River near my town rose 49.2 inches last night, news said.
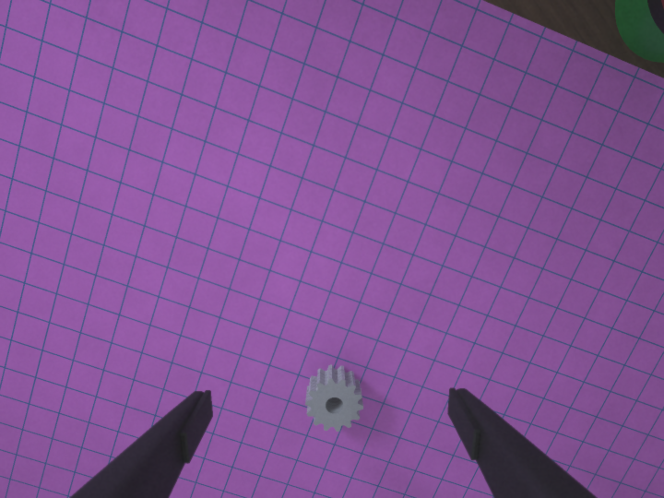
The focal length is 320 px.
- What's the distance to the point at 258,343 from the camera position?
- Around 6.7 inches.
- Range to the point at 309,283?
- Around 6.6 inches.
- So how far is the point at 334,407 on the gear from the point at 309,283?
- Around 2.6 inches.
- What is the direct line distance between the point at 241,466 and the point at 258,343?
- Around 2.9 inches.
